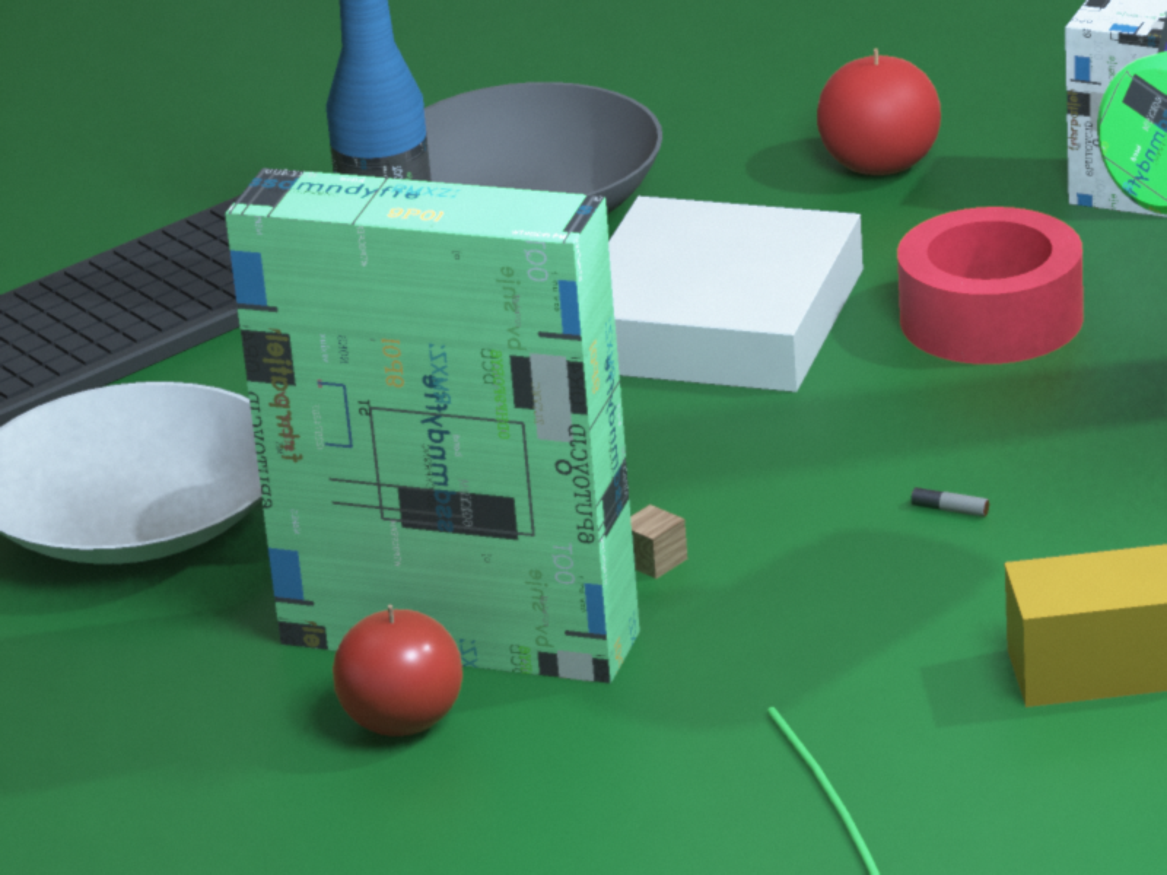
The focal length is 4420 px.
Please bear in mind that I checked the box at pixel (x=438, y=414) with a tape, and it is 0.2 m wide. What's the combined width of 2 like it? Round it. 0.4 m
